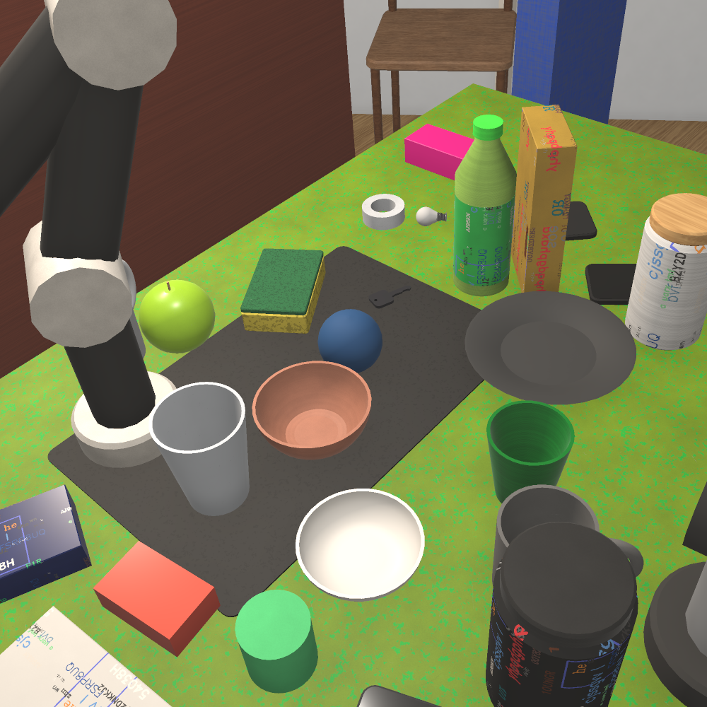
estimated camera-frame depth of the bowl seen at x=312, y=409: 0.82 meters
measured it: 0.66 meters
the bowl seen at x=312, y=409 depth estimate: 0.66 meters
